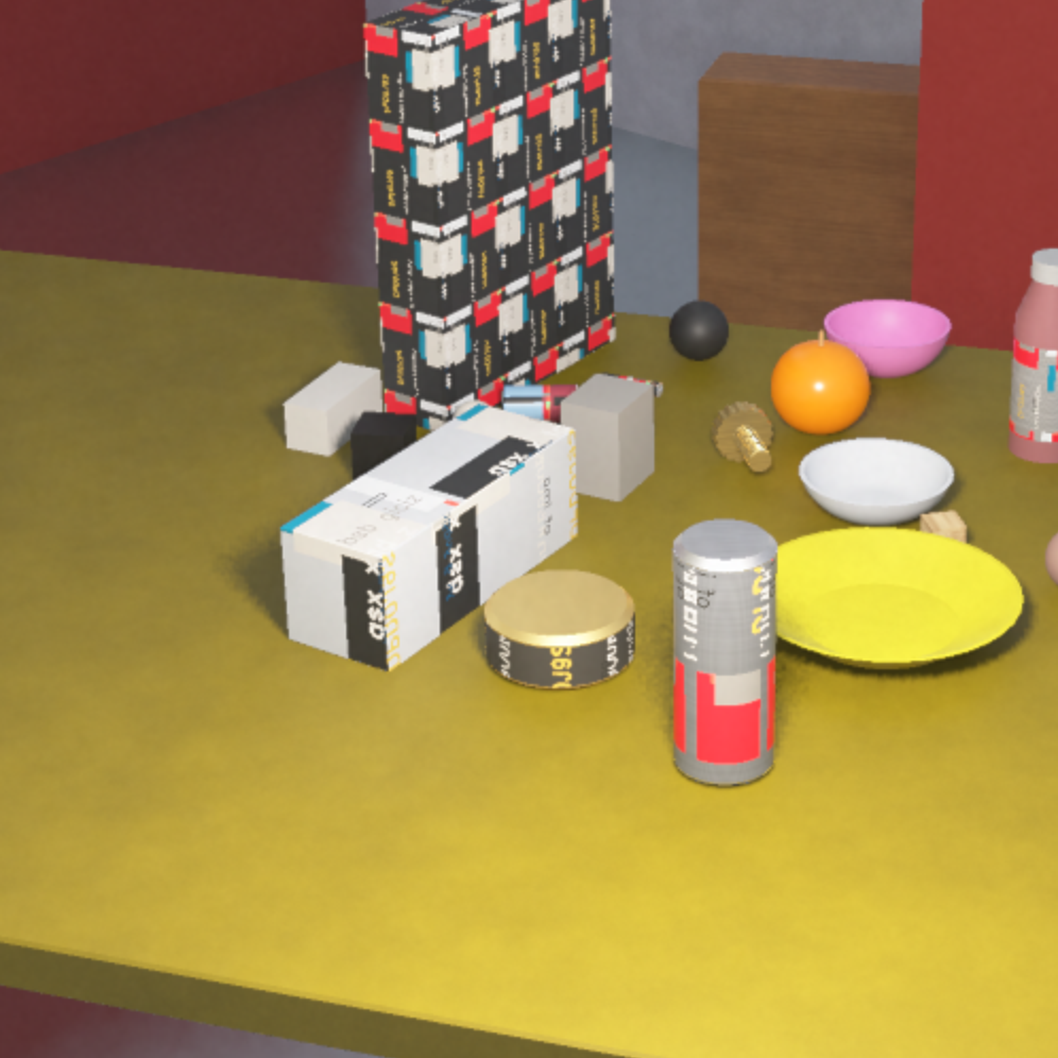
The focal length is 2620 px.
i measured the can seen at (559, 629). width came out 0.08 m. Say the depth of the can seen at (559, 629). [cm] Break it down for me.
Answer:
True size = 8.0 cm (as stated)
Endpoints: (485, 629), (634, 629)
Apparent size = 634 − 485 = 149 px
Distance from the camera = focal length × true size / apparent size = 2620 × 8.0 / 149 = 140.7 cm
